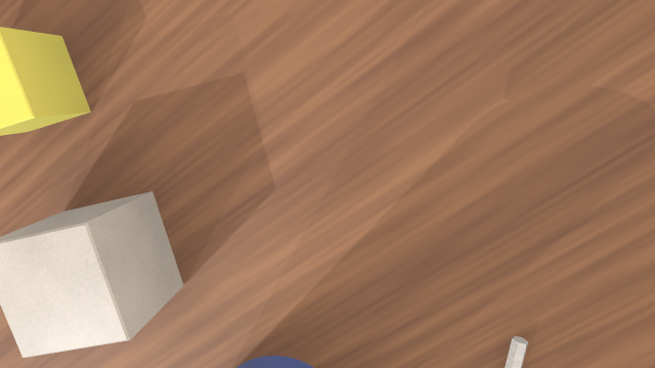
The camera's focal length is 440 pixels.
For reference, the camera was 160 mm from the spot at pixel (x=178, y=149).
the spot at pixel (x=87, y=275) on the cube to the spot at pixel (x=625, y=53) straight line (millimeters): 177
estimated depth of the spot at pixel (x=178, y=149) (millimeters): 160
